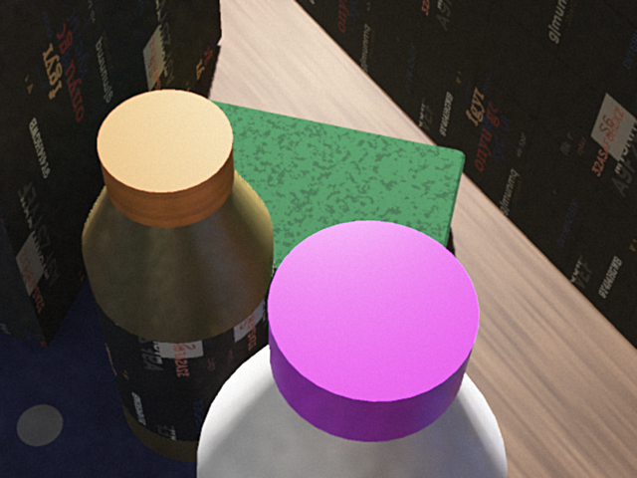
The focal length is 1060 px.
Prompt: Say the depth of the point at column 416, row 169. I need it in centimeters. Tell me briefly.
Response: Estimated at 34.7 cm.

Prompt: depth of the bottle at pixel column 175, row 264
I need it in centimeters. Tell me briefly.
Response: About 24.6 cm.

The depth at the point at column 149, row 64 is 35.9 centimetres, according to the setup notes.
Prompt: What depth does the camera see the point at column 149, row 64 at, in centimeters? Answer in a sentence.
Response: The depth is 35.9 cm.

